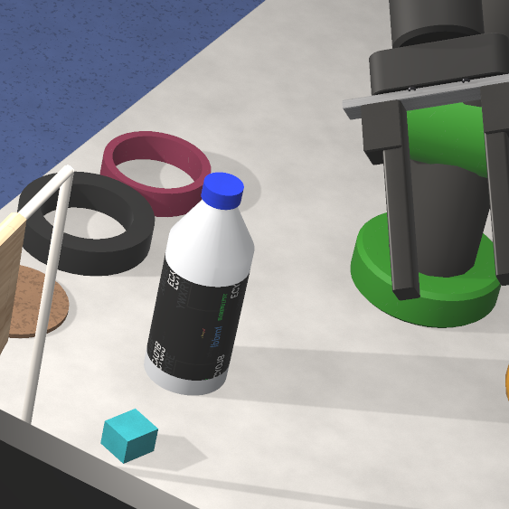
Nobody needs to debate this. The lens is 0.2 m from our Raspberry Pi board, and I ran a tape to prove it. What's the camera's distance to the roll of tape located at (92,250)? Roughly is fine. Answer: Roughly 2.3 m.
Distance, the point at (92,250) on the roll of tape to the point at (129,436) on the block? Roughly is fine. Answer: Roughly 0.2 m.
